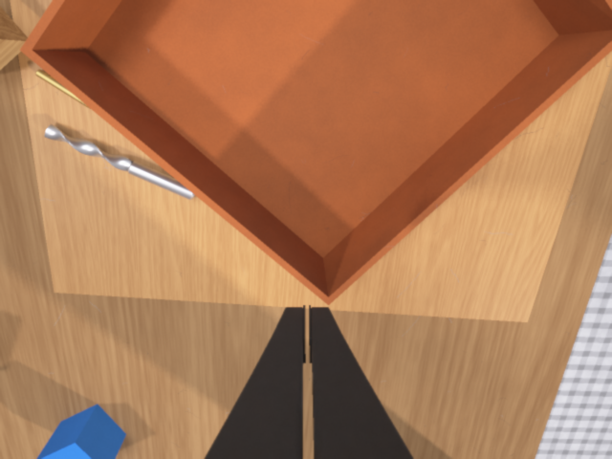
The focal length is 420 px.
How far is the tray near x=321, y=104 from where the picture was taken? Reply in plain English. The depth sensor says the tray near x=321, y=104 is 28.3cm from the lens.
Depth: 28.3cm.
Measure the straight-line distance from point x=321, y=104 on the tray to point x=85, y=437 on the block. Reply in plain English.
Straight line: 32.7cm.
